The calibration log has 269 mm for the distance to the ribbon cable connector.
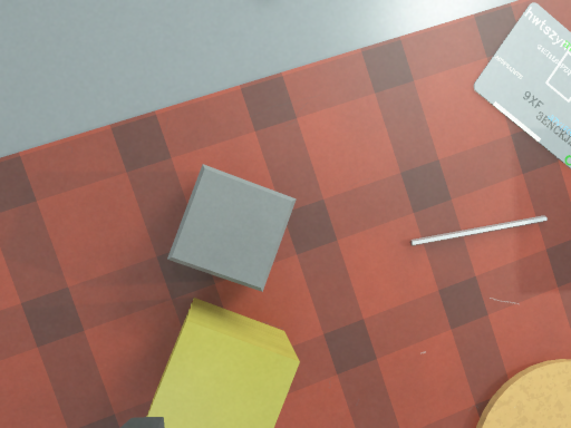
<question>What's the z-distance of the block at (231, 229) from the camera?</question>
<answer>173 mm.</answer>
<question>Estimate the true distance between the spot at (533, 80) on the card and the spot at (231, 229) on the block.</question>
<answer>168 mm.</answer>
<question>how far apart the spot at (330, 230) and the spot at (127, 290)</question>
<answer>95 mm.</answer>
